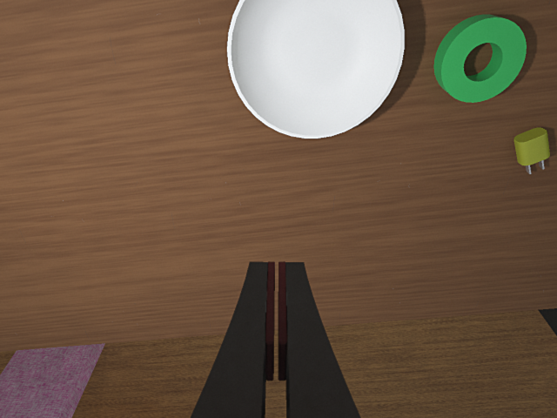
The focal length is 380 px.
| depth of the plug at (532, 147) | 14.4 inches |
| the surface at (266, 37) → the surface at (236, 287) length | 12.4 inches |
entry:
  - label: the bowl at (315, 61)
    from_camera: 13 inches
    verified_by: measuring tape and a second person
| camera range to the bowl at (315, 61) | 13 inches |
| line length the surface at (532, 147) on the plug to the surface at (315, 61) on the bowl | 8.8 inches |
